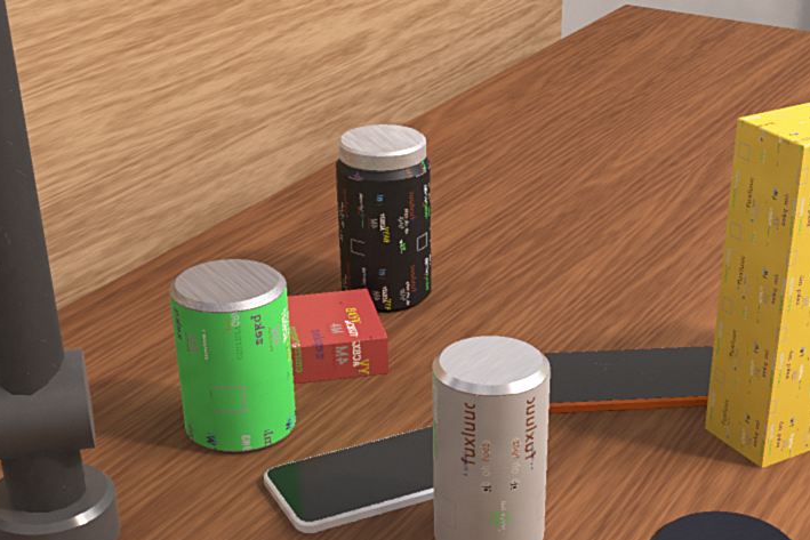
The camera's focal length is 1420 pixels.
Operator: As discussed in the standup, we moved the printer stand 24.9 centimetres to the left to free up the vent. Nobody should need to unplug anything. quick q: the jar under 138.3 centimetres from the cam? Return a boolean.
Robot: true
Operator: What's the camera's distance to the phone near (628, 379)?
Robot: 100.9 centimetres
